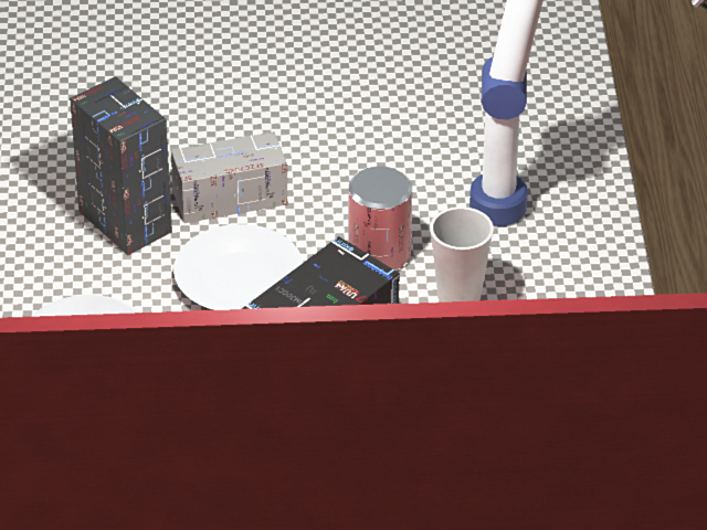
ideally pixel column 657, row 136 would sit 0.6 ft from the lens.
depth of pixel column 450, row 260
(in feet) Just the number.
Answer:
10.8
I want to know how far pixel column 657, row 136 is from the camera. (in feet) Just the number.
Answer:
16
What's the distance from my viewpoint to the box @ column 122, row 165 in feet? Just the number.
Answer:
10.9
